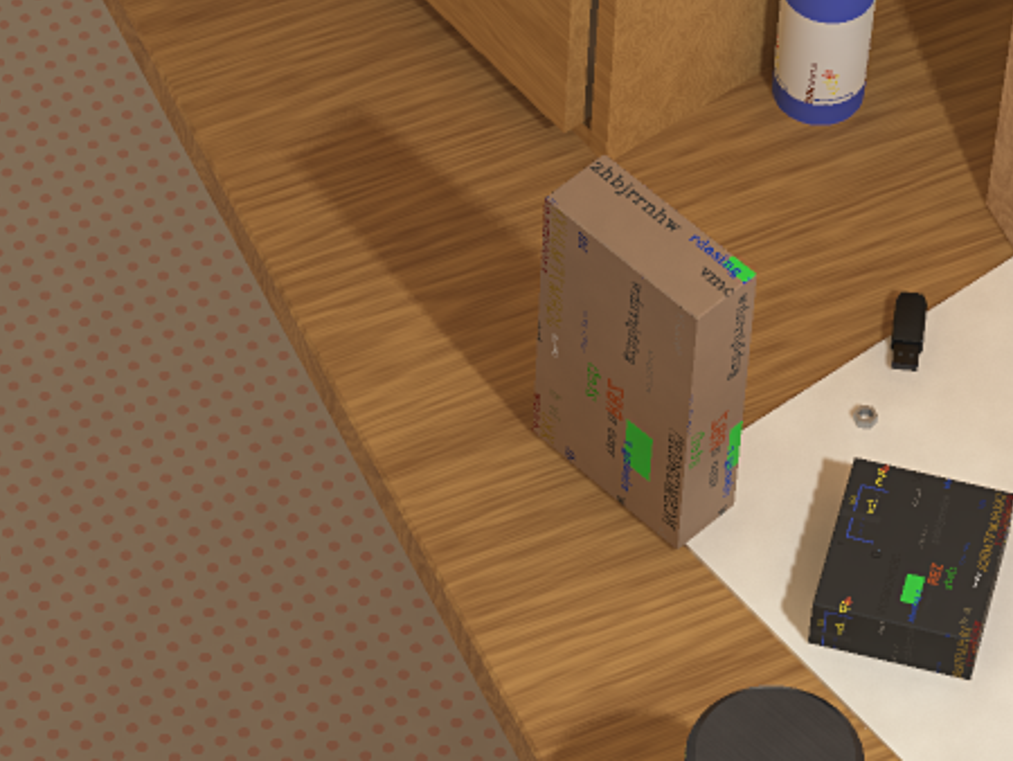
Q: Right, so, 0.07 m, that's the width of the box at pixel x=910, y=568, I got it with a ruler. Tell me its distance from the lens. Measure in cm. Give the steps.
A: True size = 7.0 cm (given)
Edge pixels: (830, 549), (994, 587)
Size in the image = sqrt((994 - 830)^2 + (587 - 549)^2) = 168 px
Focal length: about 5570 px
Depth = focal length * true size / size in the image = 5570 * 7.0 / 168 = 232.1 cm
